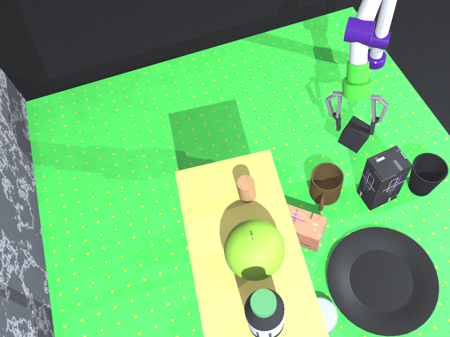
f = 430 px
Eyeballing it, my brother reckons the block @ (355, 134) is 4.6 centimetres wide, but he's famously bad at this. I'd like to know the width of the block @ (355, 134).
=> 6.1 centimetres.
